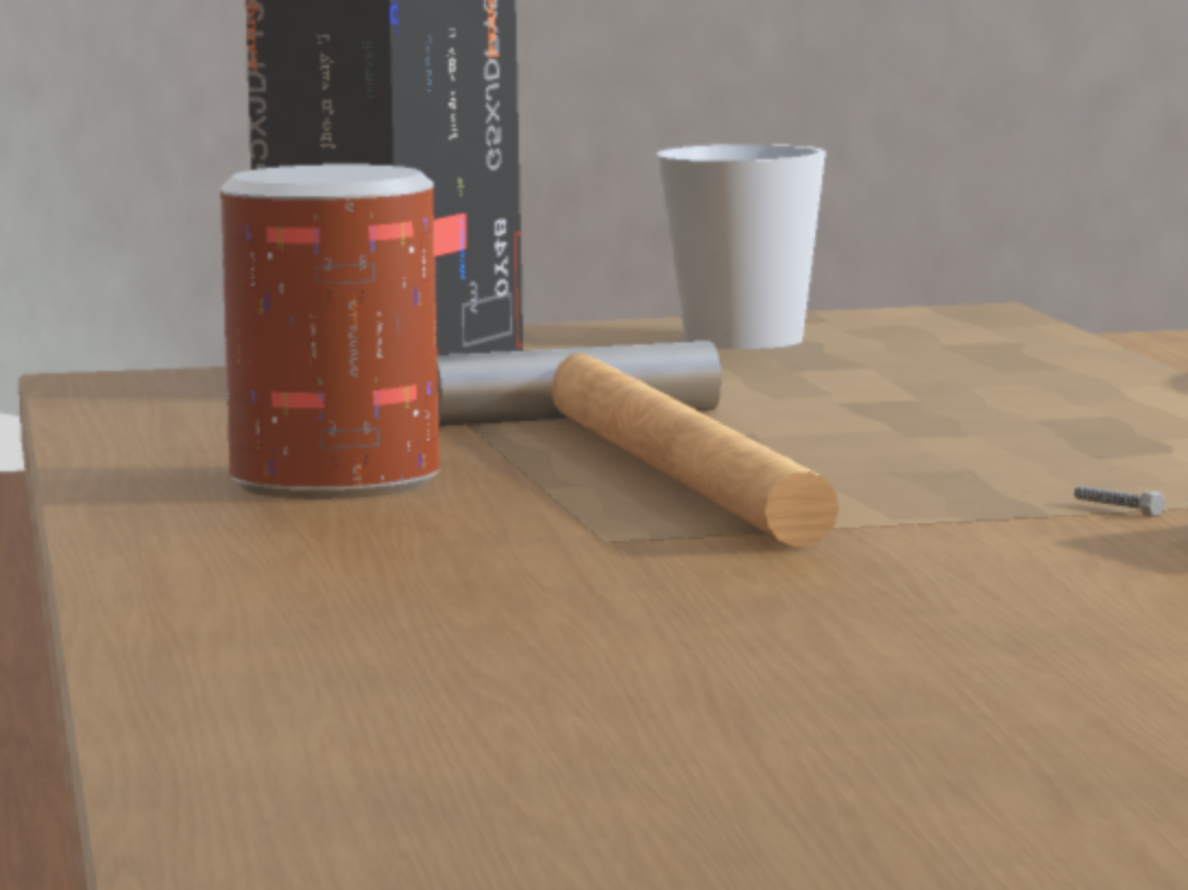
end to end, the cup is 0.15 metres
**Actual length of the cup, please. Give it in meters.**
0.15 metres

